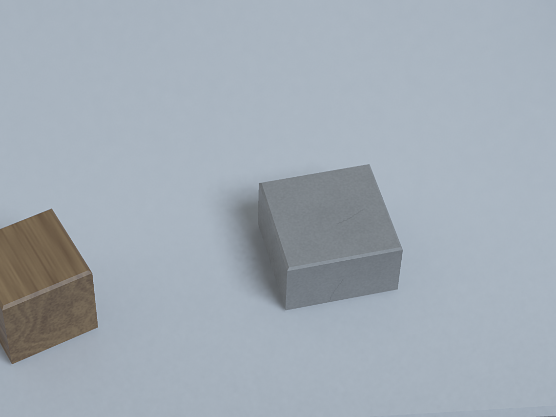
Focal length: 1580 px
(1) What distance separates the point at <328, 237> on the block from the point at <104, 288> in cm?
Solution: About 6.7 centimeters
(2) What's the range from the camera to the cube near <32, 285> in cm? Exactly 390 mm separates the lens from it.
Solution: 39 centimeters
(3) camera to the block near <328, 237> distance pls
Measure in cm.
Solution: About 41.1 centimeters
